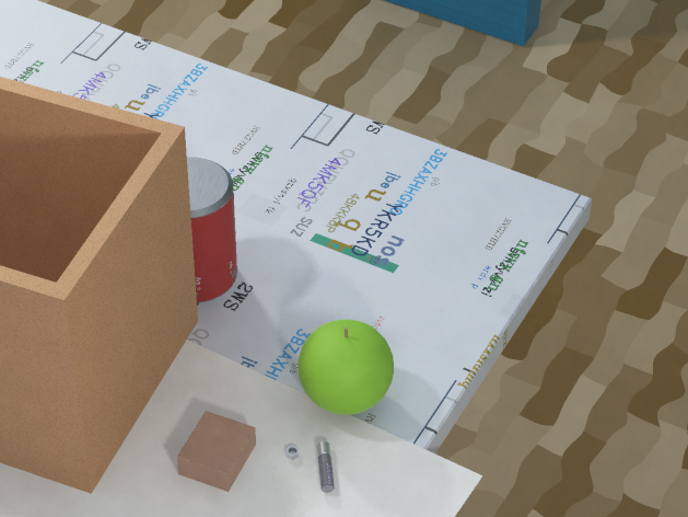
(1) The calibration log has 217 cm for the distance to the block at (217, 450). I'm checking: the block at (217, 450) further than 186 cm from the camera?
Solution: Yes.
